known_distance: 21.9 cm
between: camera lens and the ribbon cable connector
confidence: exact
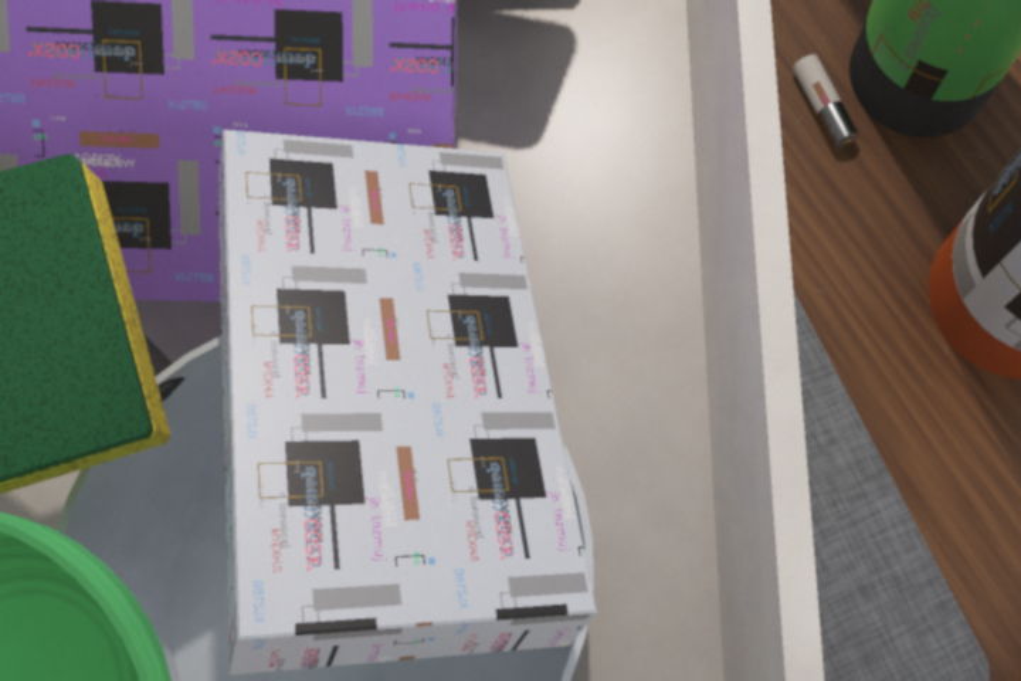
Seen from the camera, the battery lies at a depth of 59.4 cm.
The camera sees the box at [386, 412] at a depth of 37.9 cm.
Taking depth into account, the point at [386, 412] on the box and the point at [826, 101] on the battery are 32.2 cm apart.
